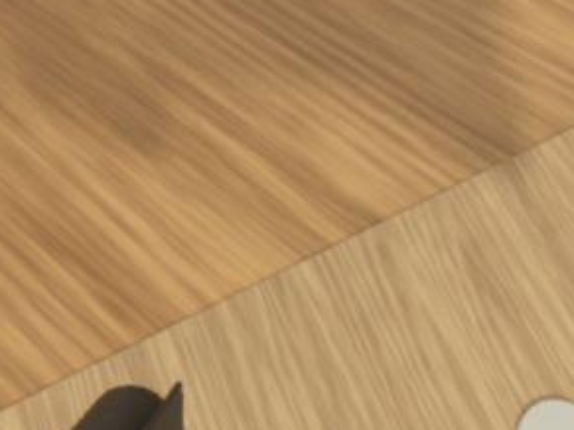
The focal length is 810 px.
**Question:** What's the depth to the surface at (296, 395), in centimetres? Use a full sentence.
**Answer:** The scene depth at the surface at (296, 395) is 25cm.

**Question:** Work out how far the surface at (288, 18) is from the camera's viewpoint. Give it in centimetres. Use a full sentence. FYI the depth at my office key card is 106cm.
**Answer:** The surface at (288, 18) is at a depth of 30cm.

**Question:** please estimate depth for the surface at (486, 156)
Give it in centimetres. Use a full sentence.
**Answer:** The camera sees the surface at (486, 156) at a depth of 26cm.

